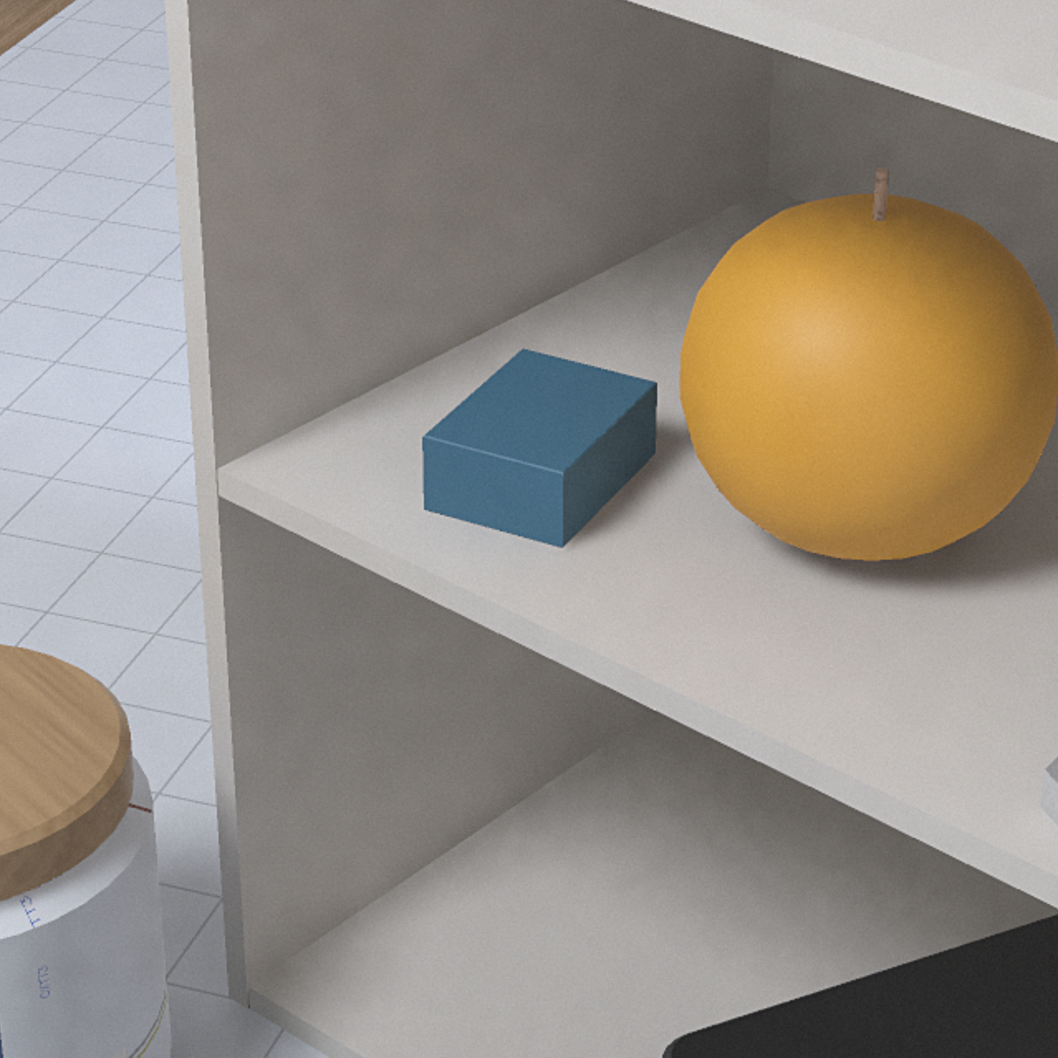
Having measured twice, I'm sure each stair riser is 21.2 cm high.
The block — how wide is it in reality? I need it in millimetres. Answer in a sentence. The block measures 43 mm across.
